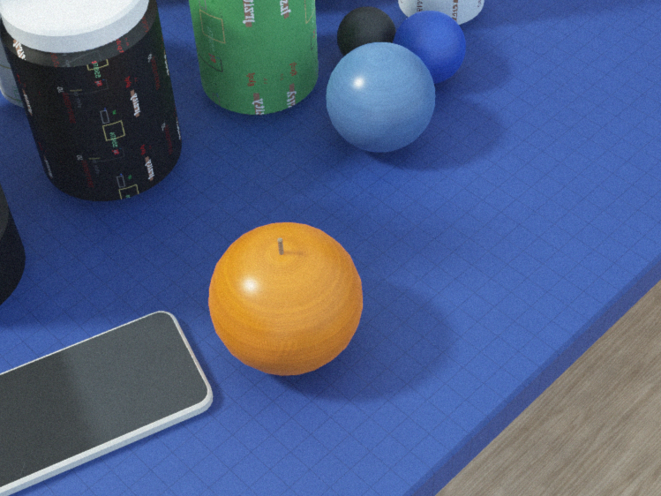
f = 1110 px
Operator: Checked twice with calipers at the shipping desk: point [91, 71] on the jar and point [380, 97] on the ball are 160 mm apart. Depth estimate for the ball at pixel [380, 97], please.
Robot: About 620 mm.
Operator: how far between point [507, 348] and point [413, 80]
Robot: About 161 mm.
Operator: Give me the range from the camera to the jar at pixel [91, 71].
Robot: About 567 mm.
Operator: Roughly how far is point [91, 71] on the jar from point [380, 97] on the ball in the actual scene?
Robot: 160 mm.
